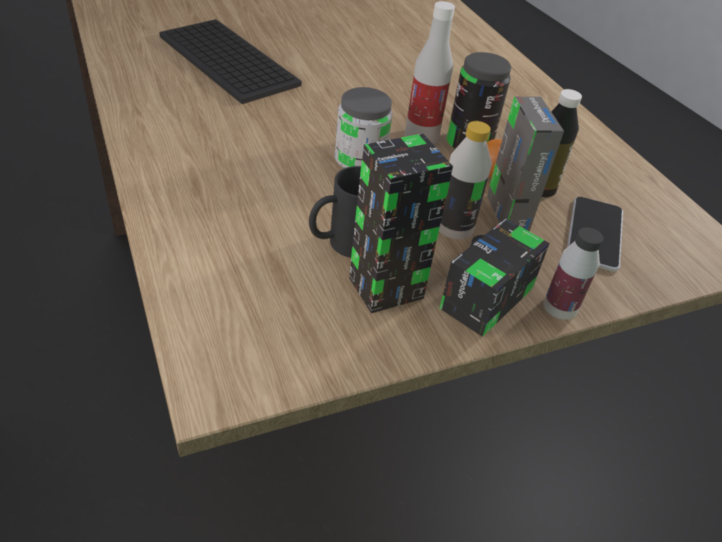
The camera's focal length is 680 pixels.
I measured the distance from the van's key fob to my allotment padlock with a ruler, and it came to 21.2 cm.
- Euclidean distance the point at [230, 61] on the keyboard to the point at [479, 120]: 49.8 cm
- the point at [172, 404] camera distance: 73.5 cm
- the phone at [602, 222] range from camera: 103 cm
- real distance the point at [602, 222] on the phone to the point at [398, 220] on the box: 42.1 cm
